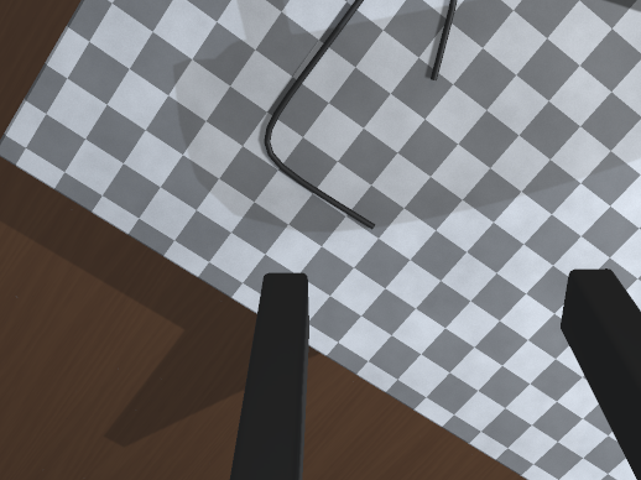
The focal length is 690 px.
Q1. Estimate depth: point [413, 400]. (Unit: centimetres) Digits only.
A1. 53.6

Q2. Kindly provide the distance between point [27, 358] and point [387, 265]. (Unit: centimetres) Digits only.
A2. 112.6

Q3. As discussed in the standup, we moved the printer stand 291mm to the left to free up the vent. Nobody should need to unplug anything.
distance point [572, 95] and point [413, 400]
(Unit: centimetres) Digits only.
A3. 25.4

